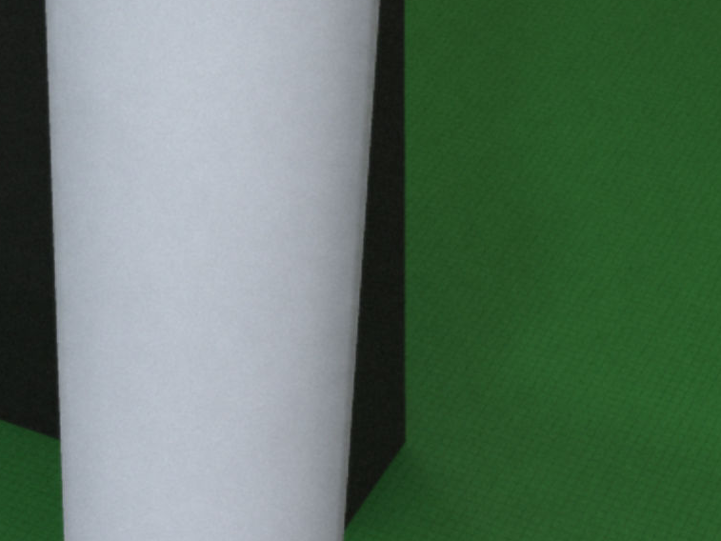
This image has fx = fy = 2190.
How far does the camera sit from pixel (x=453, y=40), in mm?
about 3041 millimetres

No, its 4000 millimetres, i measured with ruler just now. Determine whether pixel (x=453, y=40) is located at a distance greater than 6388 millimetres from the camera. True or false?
false

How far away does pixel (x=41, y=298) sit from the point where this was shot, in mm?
about 3003 millimetres

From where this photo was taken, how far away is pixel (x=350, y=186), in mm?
about 558 millimetres

